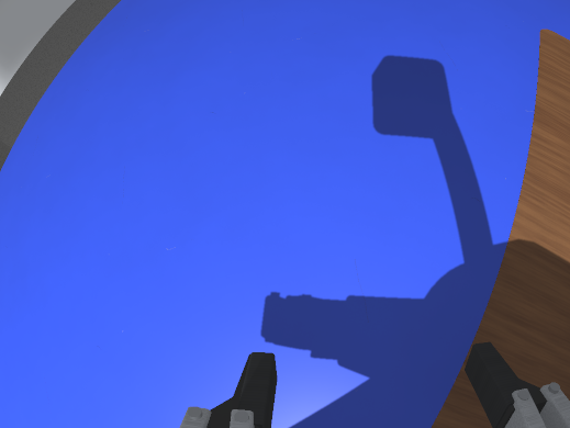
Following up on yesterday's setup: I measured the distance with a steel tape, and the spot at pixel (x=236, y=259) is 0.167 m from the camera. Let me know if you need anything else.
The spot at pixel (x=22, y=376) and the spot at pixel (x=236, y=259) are 0.225 m apart.
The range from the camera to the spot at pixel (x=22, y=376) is 0.179 m.
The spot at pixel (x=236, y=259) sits 0.167 m from the camera.
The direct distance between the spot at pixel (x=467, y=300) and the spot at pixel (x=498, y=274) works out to 0.022 m.
